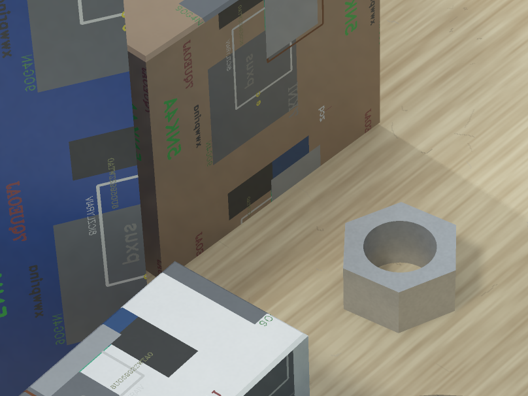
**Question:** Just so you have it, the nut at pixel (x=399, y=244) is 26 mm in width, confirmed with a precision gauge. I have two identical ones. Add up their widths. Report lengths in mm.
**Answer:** 52 mm

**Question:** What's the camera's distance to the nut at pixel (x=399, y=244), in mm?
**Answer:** roughly 652 mm

